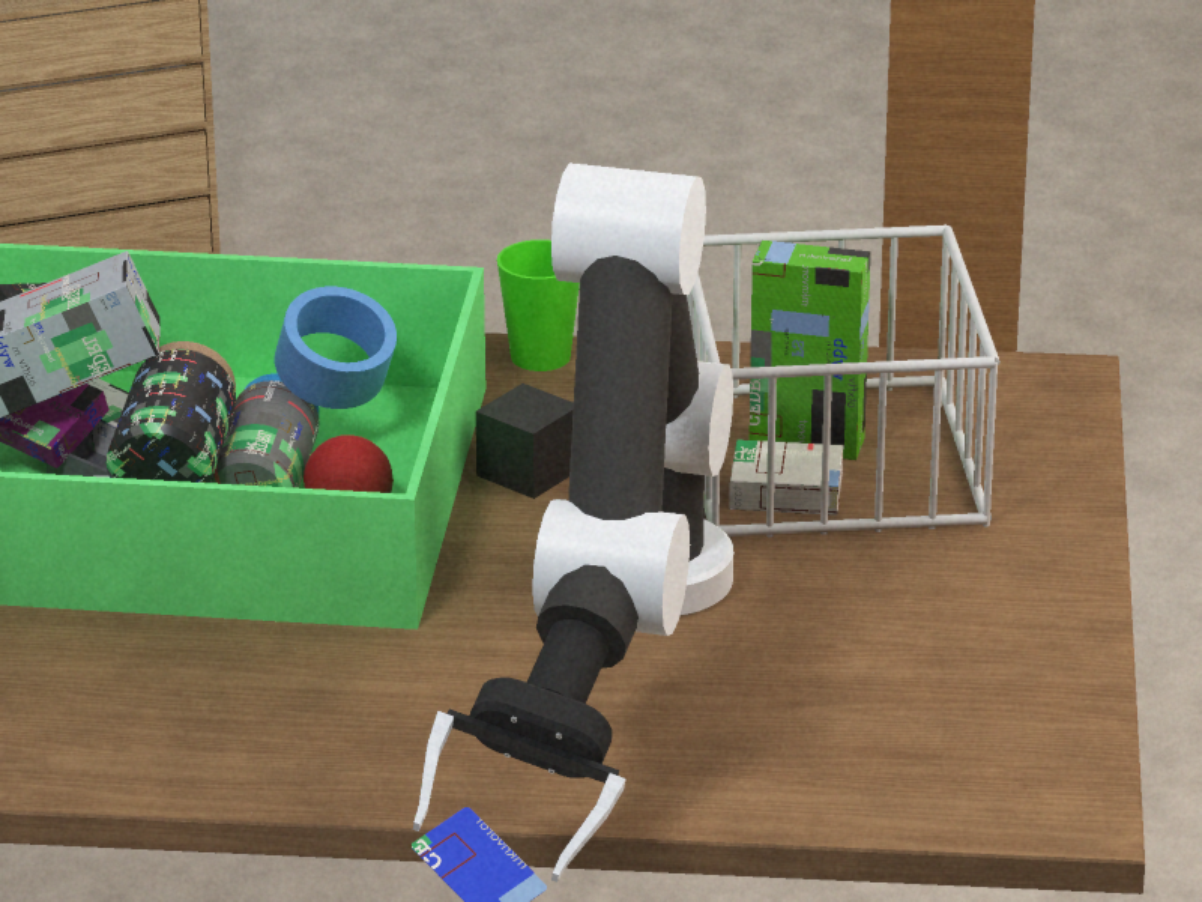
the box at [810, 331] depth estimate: 3.61 m.
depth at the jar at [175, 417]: 3.46 m.
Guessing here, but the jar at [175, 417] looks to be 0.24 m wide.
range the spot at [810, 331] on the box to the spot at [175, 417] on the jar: 0.55 m.
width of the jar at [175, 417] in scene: 0.08 m.
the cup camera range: 3.76 m.
